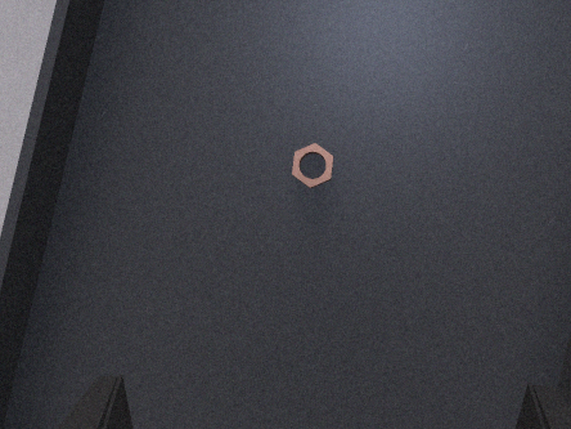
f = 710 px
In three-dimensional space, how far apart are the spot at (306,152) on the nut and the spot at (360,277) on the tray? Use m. 0.046 m.
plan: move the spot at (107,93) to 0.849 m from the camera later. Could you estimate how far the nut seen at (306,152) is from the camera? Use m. 0.233 m.
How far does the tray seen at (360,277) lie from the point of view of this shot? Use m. 0.238 m.
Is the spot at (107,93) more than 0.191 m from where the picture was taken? Yes.
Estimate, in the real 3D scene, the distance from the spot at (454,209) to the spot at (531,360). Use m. 0.056 m.
